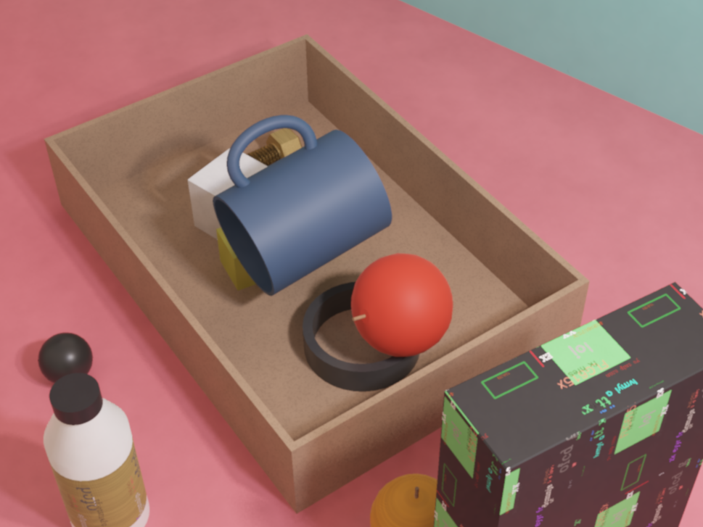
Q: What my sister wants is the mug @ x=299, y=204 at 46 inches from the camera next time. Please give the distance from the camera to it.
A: 33.1 inches.
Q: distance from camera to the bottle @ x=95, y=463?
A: 28.1 inches.
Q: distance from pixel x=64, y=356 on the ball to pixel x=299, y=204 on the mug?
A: 8.1 inches.
